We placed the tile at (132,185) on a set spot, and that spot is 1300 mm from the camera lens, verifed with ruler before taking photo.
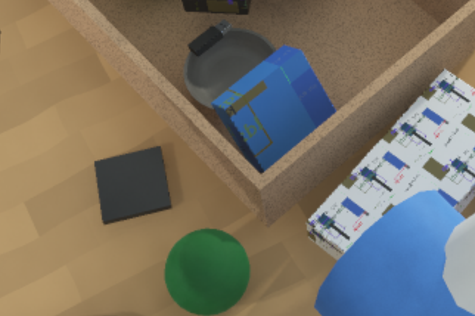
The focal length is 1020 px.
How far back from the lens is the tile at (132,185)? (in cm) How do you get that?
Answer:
Depth = 130.0 cm (given)
So the depth is 130.0 cm.
